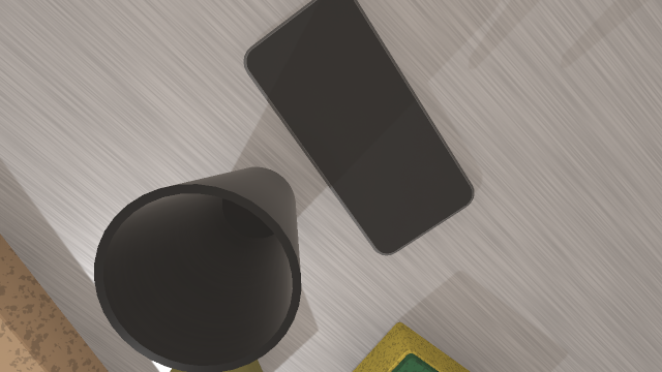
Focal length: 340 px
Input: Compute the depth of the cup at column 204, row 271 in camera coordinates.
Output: That's 6.5 inches.
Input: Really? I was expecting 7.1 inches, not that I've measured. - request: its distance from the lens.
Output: The cup at column 204, row 271 sits about 6.5 inches away.
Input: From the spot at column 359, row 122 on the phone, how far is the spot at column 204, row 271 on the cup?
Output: ~4.5 inches
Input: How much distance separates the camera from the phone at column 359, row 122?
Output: Its depth is about 7.7 inches.
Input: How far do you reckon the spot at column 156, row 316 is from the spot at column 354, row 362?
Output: I get 6.1 inches.
